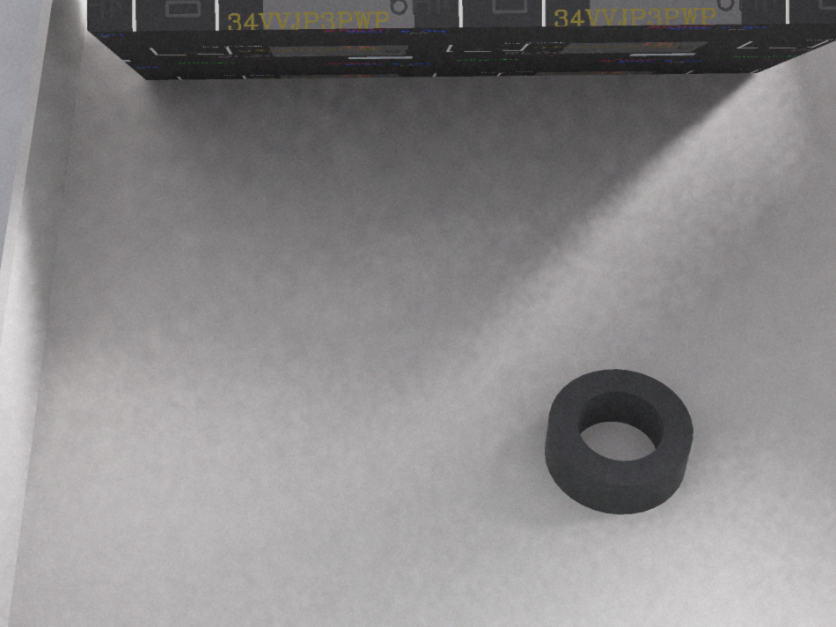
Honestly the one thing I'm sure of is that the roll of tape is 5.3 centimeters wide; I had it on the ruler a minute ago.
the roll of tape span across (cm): 5.3
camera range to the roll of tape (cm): 65.5
